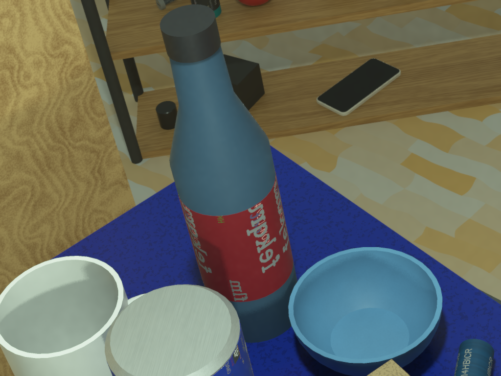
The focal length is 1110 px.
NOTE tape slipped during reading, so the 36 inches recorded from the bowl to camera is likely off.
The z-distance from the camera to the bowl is 28.3 inches.
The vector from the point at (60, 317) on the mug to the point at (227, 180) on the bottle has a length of 6.3 inches.
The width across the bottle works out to 2.3 inches.
